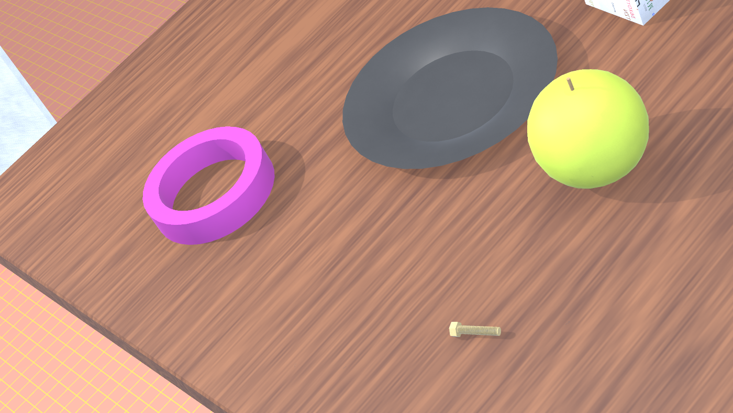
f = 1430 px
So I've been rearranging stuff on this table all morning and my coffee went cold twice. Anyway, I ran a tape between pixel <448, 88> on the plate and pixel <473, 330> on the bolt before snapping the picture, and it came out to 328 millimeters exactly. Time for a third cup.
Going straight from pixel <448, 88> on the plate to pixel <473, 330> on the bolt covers 328 millimeters.
